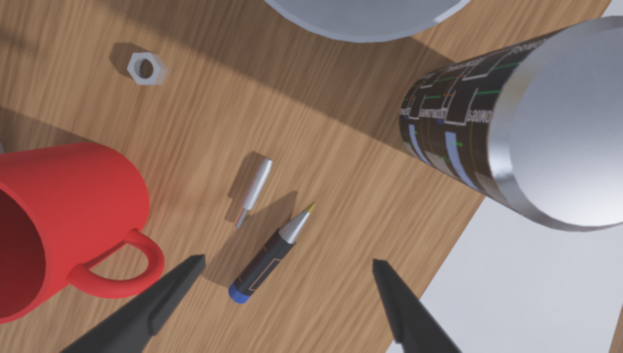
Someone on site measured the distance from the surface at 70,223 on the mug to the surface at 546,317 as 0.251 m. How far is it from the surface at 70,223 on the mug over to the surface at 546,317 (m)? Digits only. 0.251
